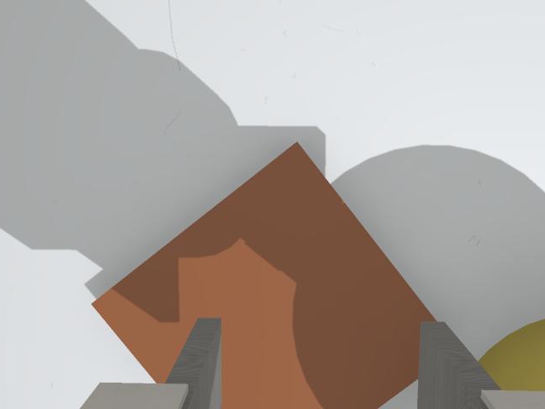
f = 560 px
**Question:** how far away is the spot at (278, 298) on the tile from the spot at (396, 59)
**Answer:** around 8.3 centimetres

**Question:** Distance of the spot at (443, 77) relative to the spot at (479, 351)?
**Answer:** around 8.9 centimetres

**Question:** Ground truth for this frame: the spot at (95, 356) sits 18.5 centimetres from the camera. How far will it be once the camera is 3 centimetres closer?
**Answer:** 15.5 centimetres

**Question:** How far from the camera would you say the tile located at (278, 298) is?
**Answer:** around 17.2 centimetres

